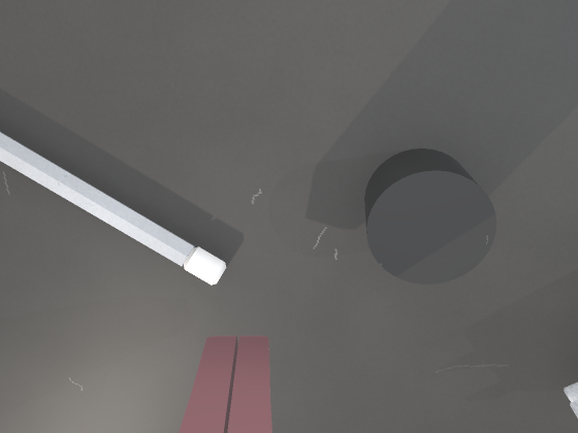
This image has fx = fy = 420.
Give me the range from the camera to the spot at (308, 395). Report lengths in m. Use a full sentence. The camera is separated from the spot at (308, 395) by 0.132 metres.
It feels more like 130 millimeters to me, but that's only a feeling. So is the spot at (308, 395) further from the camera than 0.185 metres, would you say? no
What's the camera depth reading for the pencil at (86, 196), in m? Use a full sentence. The pencil at (86, 196) is at a depth of 0.109 metres.
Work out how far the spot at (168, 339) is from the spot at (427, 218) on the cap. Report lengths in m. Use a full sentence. Between the spot at (427, 218) on the cap and the spot at (168, 339), the distance is 0.09 metres.
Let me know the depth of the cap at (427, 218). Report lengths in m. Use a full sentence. In camera coordinates, the cap at (427, 218) has a depth of 0.085 metres.
